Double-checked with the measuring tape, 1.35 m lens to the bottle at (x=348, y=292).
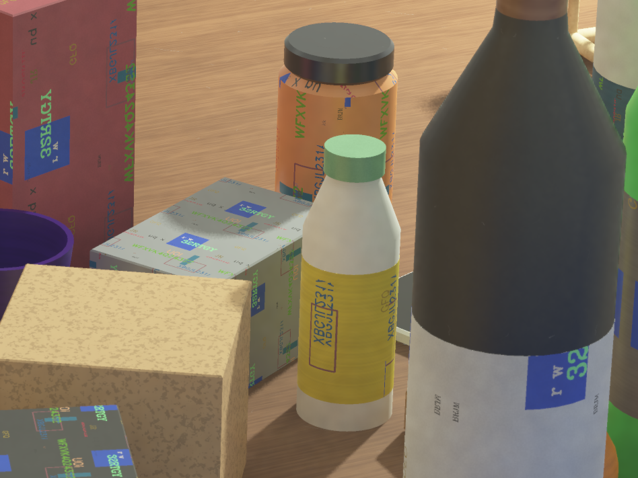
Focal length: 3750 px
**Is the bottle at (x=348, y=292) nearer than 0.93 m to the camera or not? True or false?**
False.

